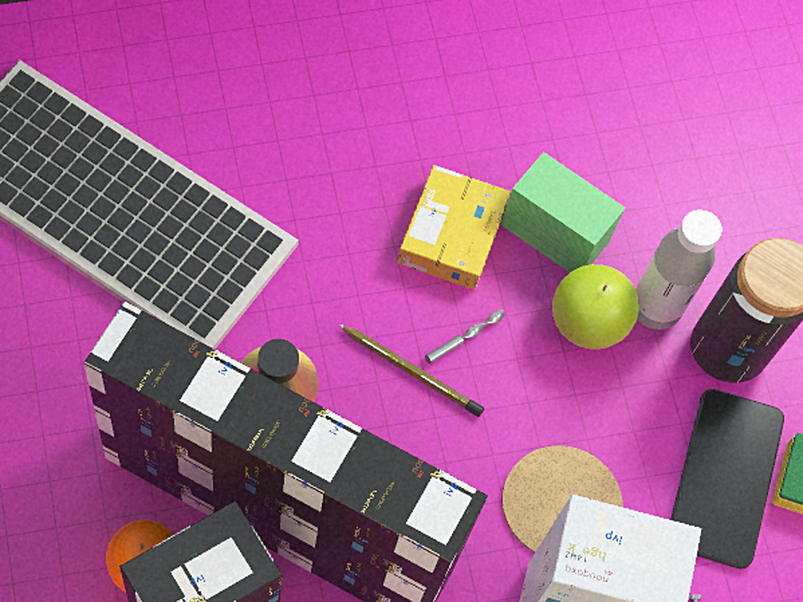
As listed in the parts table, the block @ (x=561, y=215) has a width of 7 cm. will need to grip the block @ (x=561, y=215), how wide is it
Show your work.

Real size = 7.0 cm (from the question)
There's nothing to calculate: the width is 7.0 cm.
